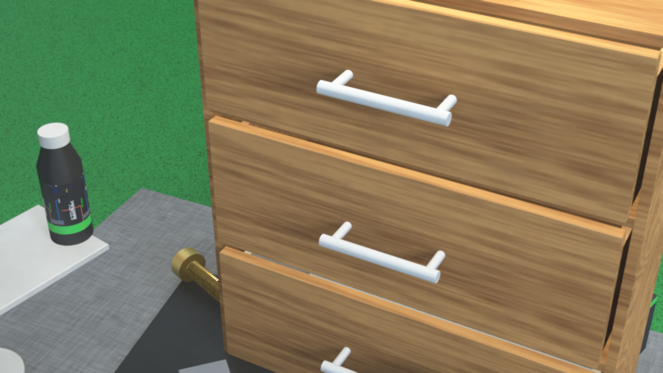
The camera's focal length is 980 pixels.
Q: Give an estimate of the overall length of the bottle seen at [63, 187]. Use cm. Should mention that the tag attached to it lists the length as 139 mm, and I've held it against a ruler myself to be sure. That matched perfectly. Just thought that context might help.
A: 13.9
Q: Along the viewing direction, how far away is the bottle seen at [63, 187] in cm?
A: 103.4
